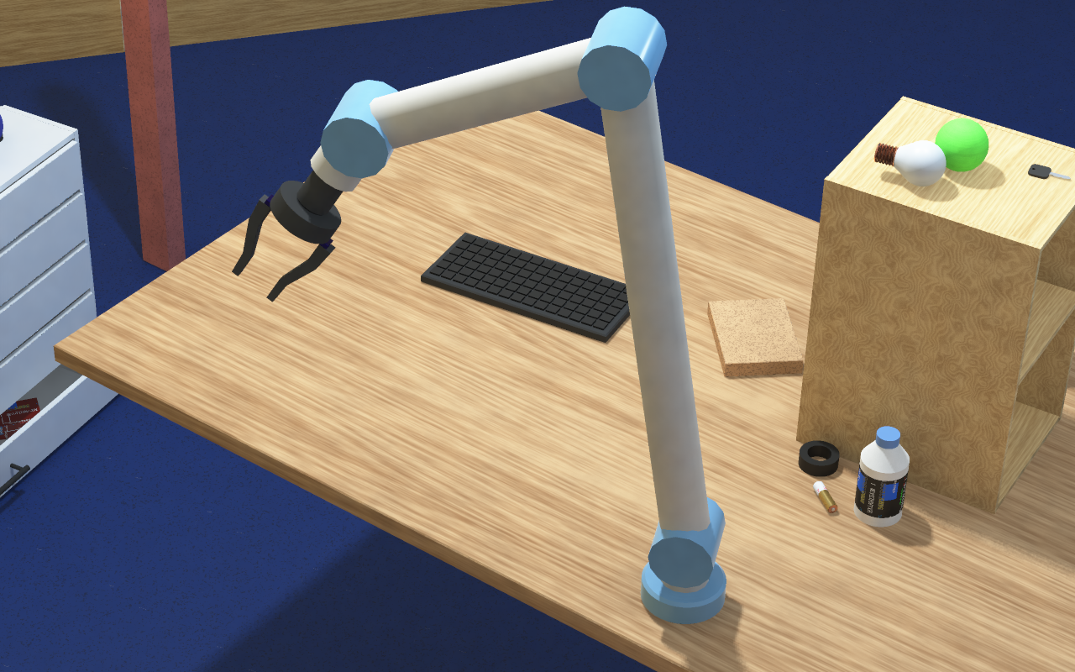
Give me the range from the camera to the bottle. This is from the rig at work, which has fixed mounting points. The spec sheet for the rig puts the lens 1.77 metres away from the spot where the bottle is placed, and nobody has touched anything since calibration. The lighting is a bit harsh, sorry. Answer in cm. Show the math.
Depth ≈ 177.0 cm (as stated)
There's nothing to calculate: the depth is 177.0 cm.
